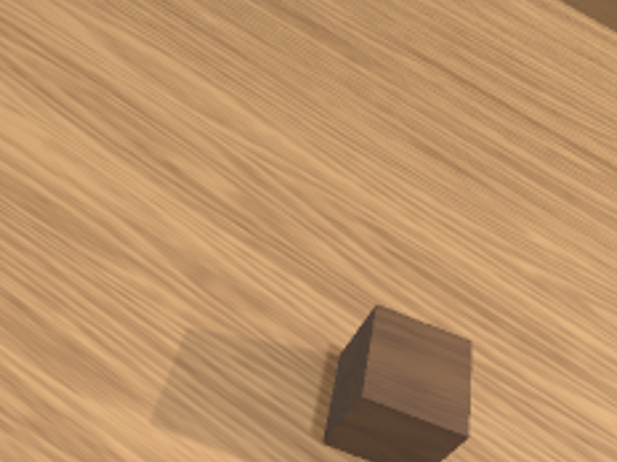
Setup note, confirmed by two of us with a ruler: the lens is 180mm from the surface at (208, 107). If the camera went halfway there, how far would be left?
90mm
